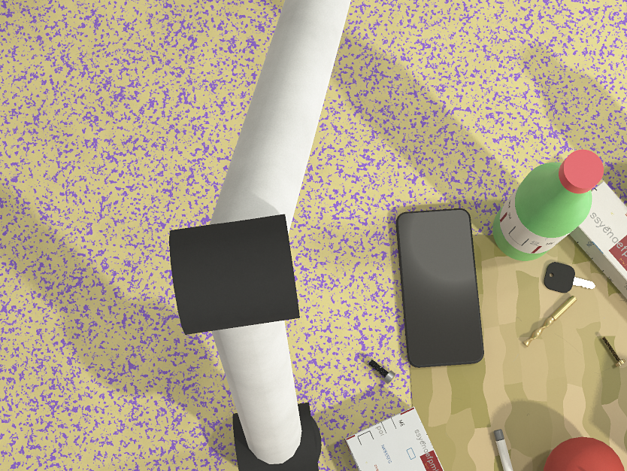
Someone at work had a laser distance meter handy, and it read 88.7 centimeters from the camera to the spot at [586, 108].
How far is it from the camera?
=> 88.7 centimeters.
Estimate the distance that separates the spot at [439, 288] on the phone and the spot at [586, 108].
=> 19.4 centimeters.
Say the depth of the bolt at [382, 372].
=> 83.8 centimeters.
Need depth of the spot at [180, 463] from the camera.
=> 83.2 centimeters.
